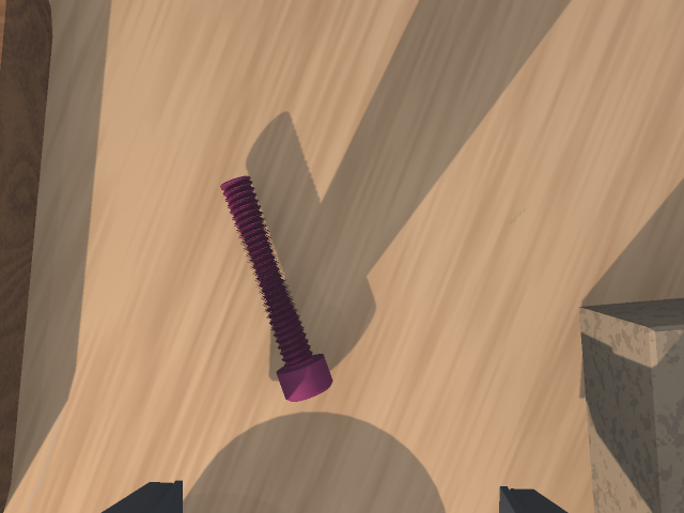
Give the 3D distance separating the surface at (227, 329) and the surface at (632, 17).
The straight-line distance between the surface at (227, 329) and the surface at (632, 17) is 5.1 inches.
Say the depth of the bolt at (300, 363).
In camera coordinates, the bolt at (300, 363) has a depth of 5 inches.
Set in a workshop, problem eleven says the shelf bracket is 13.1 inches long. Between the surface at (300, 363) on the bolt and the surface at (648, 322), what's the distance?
The Euclidean distance from the surface at (300, 363) on the bolt to the surface at (648, 322) measures 3 inches.
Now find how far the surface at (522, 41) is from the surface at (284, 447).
Between the surface at (284, 447) and the surface at (522, 41), the distance is 4.7 inches.
